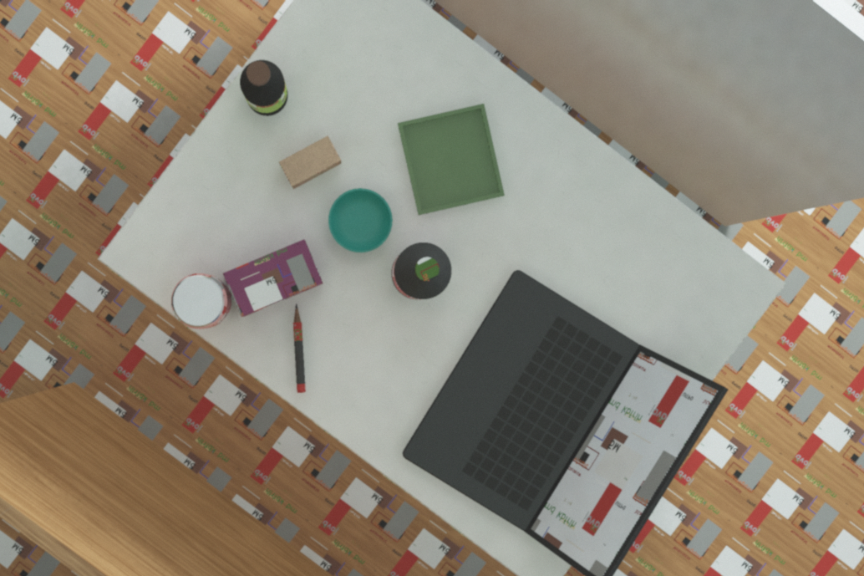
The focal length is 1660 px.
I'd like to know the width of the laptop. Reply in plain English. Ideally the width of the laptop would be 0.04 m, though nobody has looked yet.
Maybe 0.36 m.

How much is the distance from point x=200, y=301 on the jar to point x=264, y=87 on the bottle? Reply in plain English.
Close to 0.31 m.

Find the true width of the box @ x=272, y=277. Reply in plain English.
I'd estimate 0.07 m.

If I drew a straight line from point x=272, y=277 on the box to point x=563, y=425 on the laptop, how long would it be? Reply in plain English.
About 0.47 m, straight-line.

